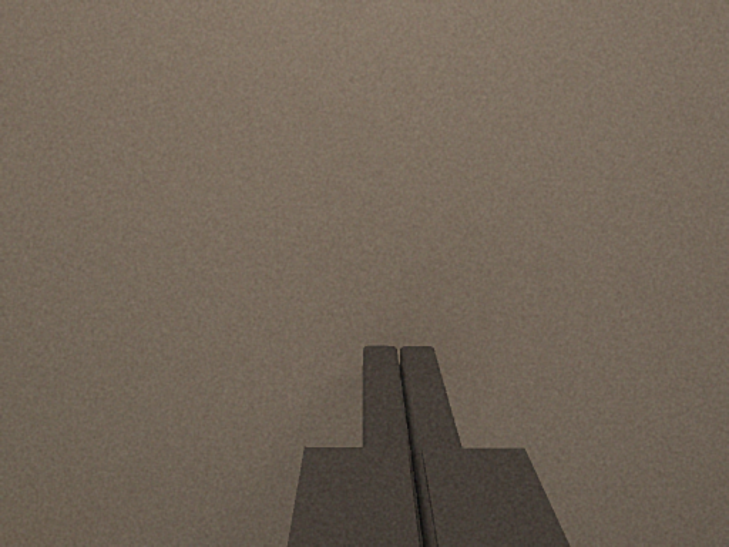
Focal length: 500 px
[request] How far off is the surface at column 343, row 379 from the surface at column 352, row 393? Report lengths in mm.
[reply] 5
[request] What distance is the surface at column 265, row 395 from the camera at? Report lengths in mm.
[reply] 154
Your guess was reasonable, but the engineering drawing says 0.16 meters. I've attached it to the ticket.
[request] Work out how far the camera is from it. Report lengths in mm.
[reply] 160
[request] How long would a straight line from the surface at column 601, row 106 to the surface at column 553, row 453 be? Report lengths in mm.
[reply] 102
